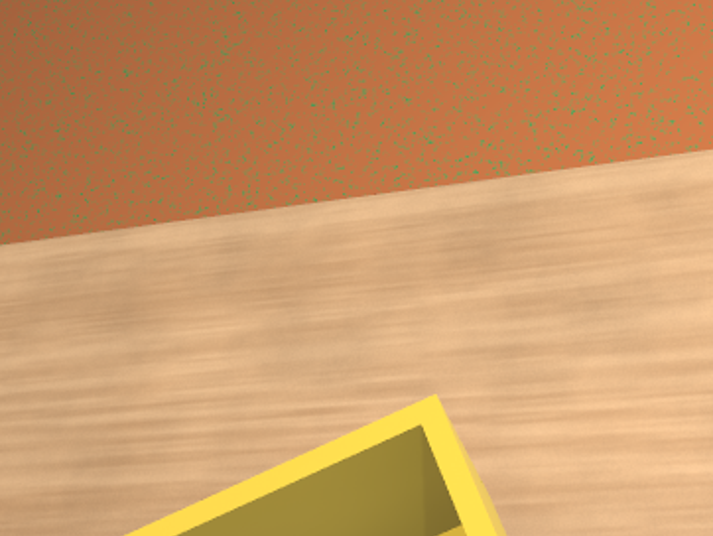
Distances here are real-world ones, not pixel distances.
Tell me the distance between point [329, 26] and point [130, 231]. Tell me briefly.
1365 millimetres or so.
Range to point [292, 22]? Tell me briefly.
1825 millimetres.
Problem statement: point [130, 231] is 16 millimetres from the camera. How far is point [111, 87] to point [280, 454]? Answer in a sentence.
The distance is about 1588 millimetres.
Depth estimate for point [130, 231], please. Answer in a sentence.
It looks closer to 479 millimetres, so I'd double-check that 16 millimetres.
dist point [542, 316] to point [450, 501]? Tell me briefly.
approx 86 millimetres
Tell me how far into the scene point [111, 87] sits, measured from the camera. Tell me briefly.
Depth: 1878 millimetres.
